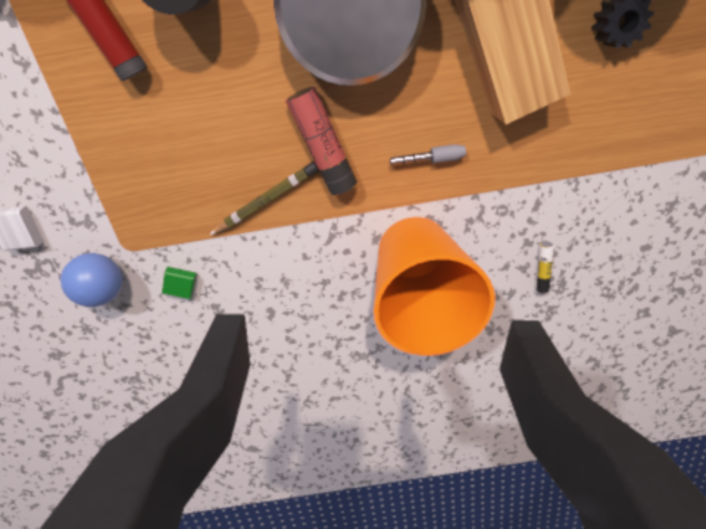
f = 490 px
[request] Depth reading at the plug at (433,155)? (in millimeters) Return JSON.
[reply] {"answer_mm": 337}
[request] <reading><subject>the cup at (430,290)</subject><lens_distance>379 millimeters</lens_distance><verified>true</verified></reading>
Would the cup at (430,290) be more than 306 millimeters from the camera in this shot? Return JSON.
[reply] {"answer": true}
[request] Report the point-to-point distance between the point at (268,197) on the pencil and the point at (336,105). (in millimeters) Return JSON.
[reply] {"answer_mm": 80}
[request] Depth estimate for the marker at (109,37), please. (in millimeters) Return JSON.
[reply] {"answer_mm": 282}
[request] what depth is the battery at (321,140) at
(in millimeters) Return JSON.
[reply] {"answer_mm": 316}
